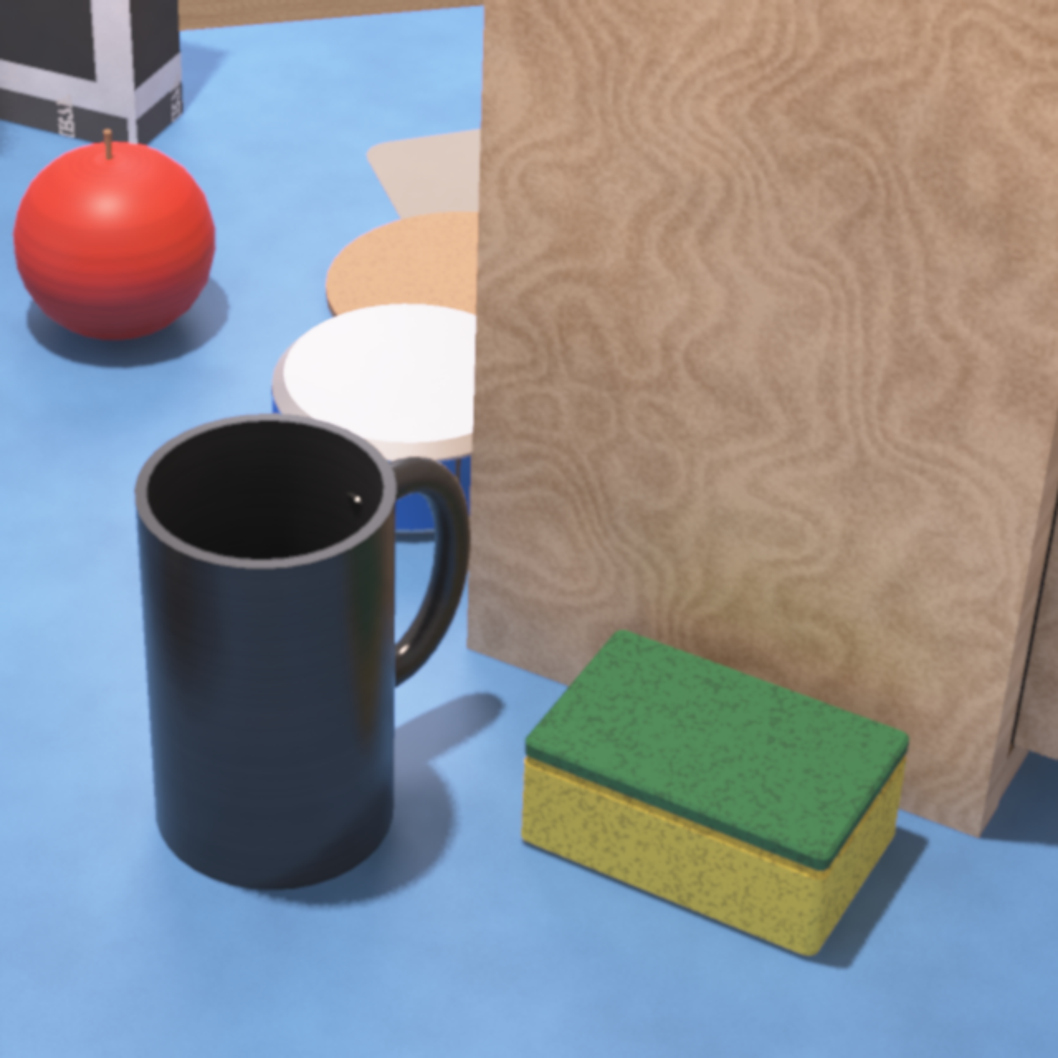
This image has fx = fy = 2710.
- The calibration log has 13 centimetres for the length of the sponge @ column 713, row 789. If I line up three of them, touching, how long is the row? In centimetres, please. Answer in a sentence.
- That would be 39 centimetres.
